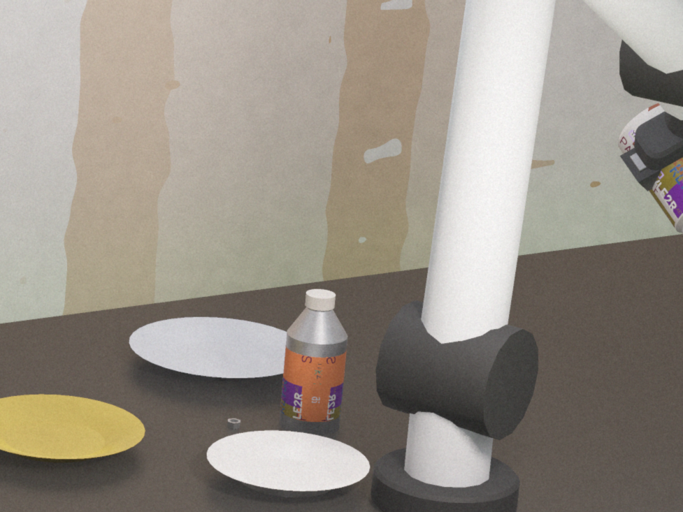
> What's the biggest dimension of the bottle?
0.15 m
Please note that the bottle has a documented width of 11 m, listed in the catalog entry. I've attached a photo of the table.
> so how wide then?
It looks closer to 0.06 m, so I'd double-check that 11 m.
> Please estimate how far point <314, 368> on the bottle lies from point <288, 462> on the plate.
0.12 m
